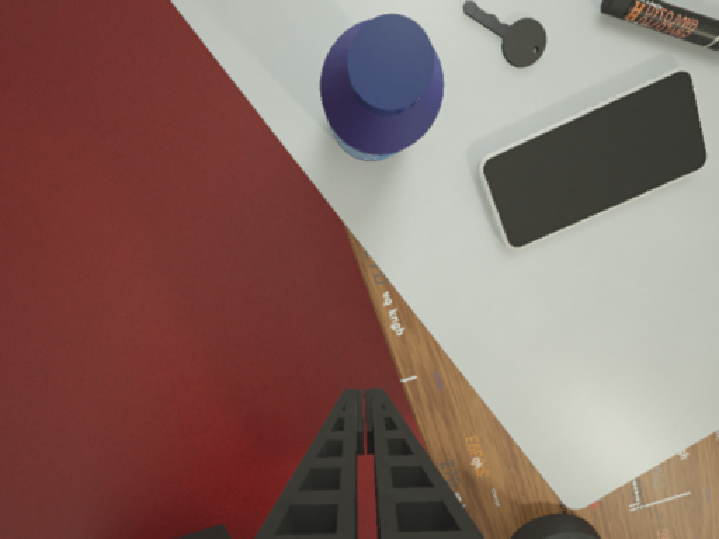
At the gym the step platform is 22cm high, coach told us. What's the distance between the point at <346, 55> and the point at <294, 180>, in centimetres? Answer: 73.7
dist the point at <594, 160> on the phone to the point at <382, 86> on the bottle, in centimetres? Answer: 18.9
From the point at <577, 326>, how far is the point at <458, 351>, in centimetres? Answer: 9.4
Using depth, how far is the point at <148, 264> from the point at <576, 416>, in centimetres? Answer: 92.8
